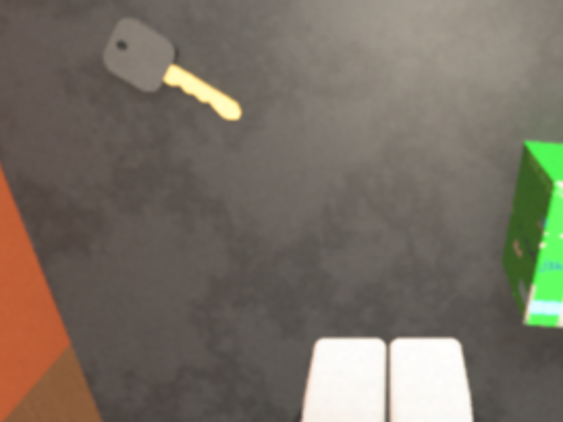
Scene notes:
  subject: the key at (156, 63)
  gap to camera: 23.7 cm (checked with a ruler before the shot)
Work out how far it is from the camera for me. The stated value is 23.7 cm.
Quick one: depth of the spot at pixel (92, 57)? That's 24.6 cm.
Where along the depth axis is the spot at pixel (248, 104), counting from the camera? Depth: 24 cm.
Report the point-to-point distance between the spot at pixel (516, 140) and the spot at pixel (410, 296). It comes to 10.3 cm.
